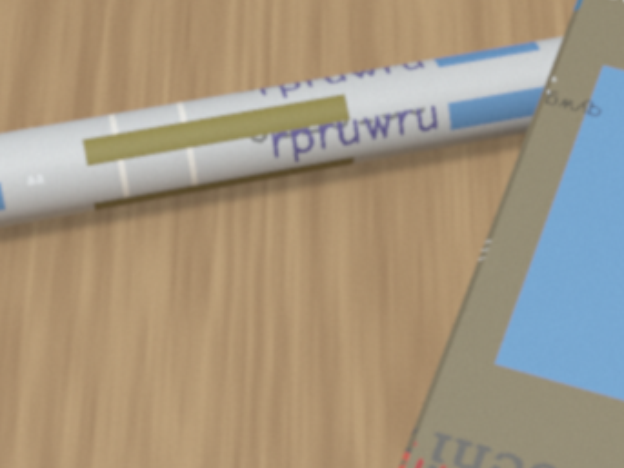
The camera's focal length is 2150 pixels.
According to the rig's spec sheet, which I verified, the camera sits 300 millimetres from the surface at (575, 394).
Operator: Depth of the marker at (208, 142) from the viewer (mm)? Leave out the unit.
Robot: 404
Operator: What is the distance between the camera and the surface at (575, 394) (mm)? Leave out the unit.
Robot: 300
